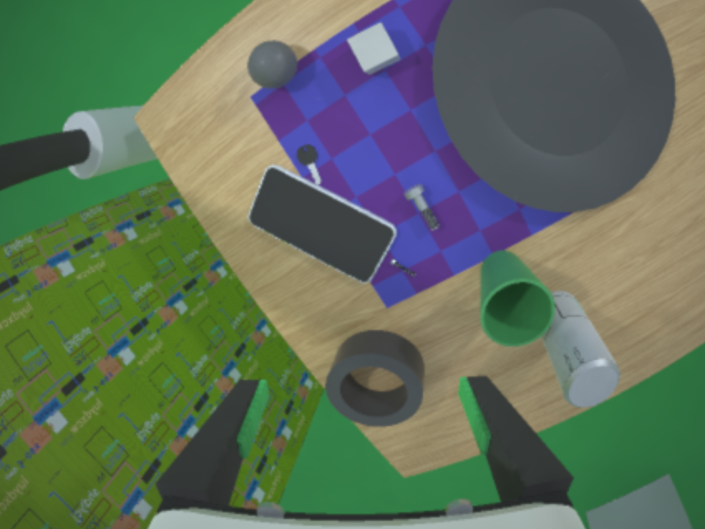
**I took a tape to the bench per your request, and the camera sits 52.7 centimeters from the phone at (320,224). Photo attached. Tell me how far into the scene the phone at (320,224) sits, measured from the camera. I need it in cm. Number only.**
52.7

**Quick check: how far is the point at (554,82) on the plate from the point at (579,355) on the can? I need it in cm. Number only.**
32.7

